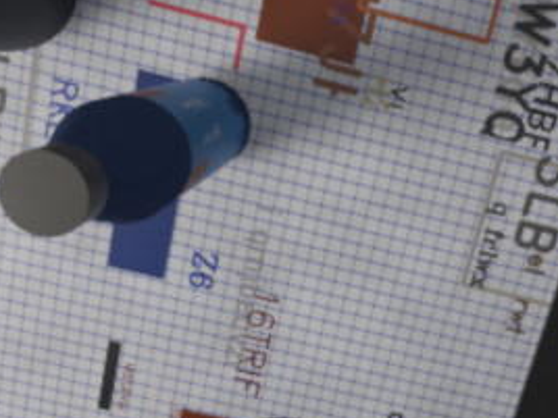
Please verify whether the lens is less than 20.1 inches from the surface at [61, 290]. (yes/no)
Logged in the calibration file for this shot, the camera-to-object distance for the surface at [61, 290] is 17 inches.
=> Yes
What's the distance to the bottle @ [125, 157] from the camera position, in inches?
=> 9.9
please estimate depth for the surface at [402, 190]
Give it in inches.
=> 14.3
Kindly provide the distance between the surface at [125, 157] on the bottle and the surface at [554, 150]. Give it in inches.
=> 9.1
